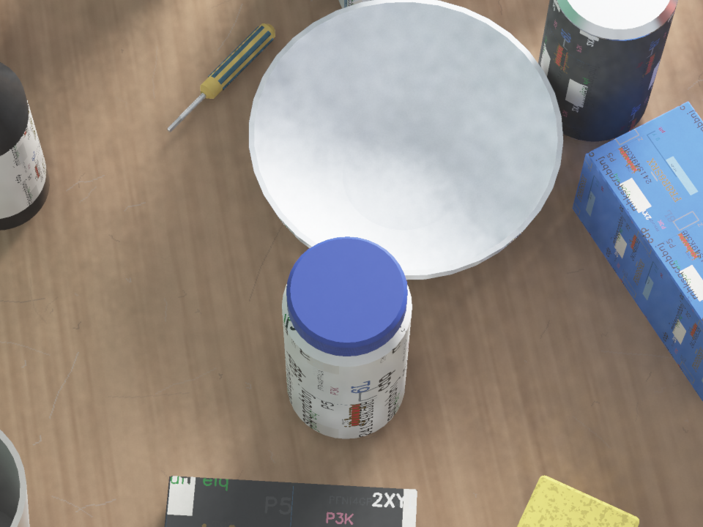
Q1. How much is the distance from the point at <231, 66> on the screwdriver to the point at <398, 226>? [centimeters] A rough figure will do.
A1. They're about 14 cm apart.

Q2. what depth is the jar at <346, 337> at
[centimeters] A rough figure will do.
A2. 95 cm, roughly.

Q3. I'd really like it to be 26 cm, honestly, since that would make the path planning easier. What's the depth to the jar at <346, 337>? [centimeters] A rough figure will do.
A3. 95 cm, roughly.

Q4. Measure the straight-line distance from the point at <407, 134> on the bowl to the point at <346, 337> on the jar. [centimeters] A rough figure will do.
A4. 22 cm

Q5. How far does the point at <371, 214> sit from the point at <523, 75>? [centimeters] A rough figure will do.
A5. About 11 cm apart.

